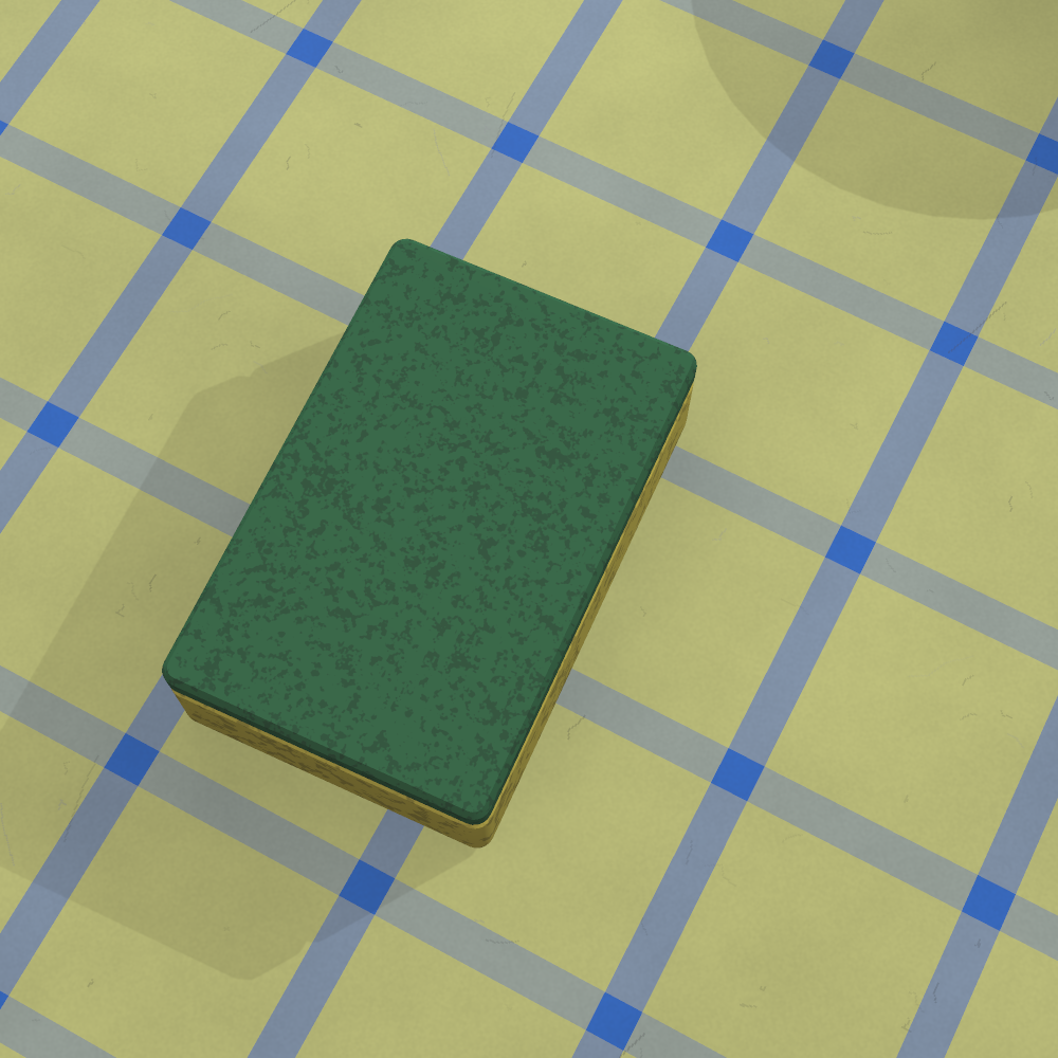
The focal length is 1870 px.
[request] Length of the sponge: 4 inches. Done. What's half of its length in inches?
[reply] 2
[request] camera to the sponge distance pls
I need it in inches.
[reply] 13
